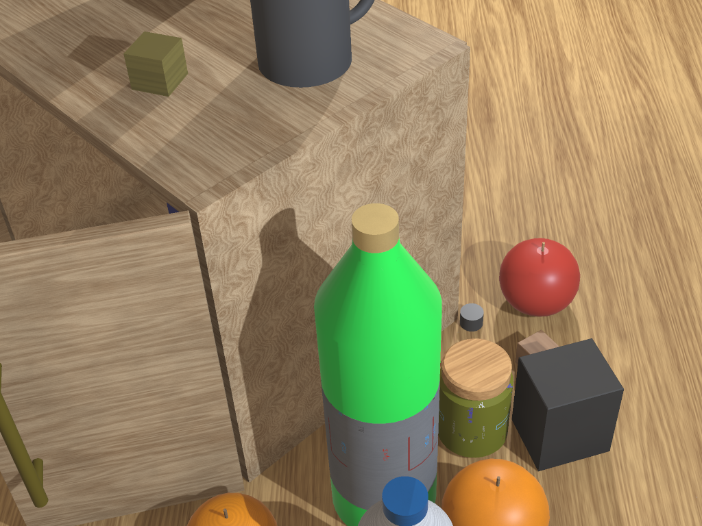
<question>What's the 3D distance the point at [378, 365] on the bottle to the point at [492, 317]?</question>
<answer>Approximately 13.5 inches</answer>
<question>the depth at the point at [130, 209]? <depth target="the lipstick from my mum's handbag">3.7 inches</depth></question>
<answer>Approximately 44.3 inches</answer>
